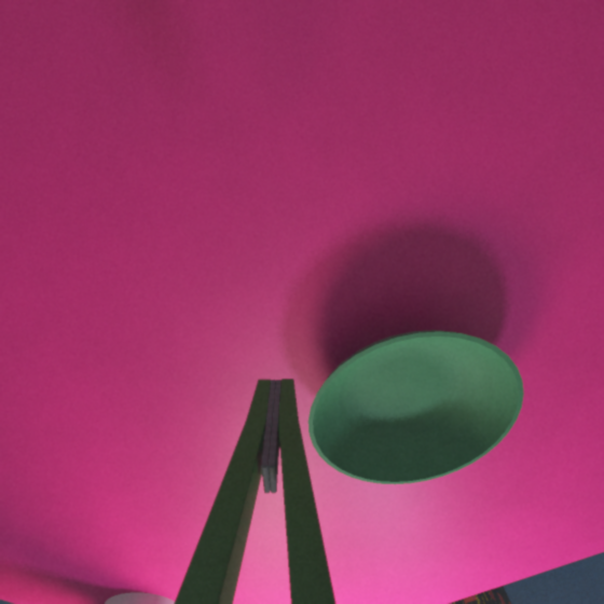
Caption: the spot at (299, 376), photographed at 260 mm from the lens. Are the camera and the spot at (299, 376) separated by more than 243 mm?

Yes

